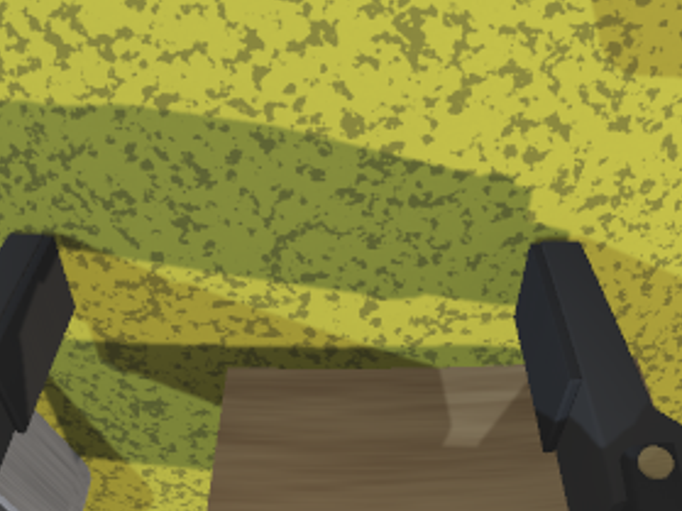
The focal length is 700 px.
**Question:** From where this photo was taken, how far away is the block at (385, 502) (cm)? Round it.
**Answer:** Somewhere near 11 cm.

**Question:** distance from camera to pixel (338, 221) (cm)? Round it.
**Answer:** Around 11 cm.

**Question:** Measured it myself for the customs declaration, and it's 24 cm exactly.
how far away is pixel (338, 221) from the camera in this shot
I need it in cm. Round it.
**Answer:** From what you told me, 24 cm.

